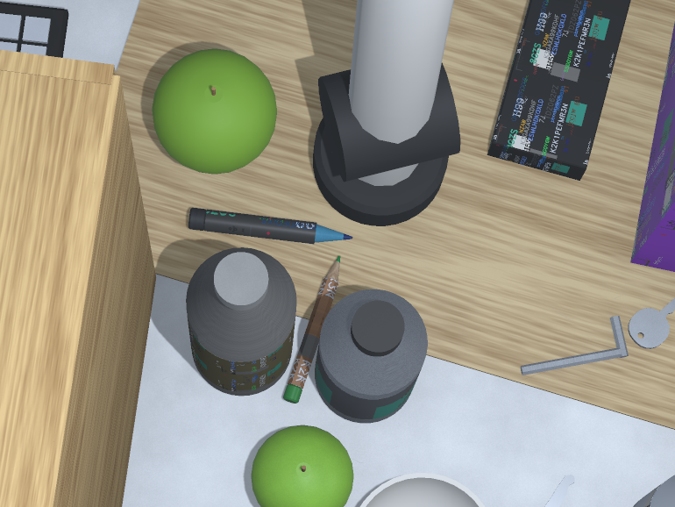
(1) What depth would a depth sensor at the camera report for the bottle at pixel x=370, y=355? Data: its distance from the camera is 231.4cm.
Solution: 231.4cm.
